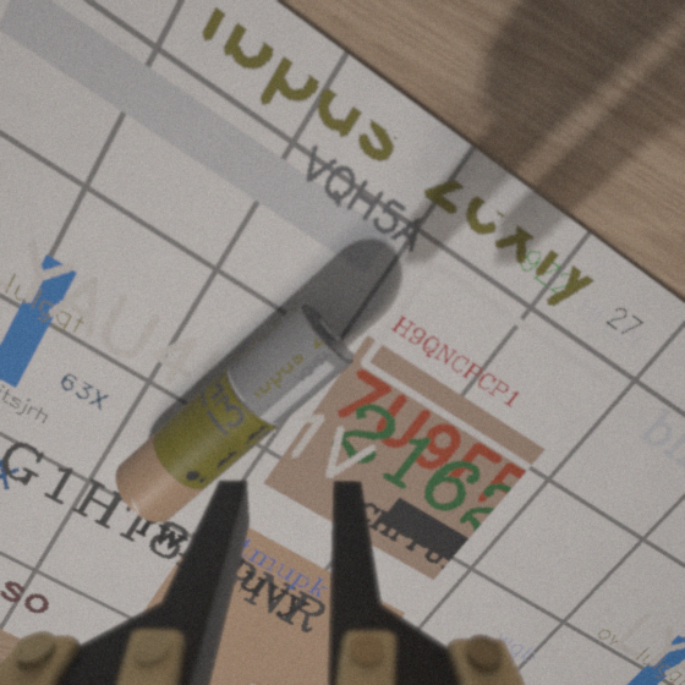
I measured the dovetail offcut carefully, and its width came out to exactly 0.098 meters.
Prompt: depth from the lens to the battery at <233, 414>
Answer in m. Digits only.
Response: 0.138

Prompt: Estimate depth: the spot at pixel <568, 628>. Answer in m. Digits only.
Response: 0.184

